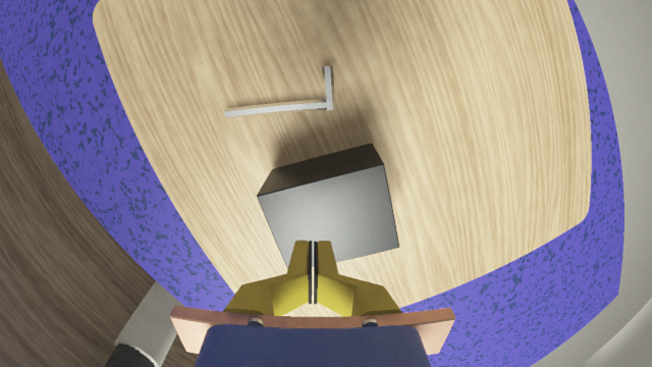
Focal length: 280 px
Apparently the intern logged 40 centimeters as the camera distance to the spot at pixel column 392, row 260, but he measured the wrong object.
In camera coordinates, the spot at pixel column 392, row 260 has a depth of 25.1 centimeters.
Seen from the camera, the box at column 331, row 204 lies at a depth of 17.1 centimeters.
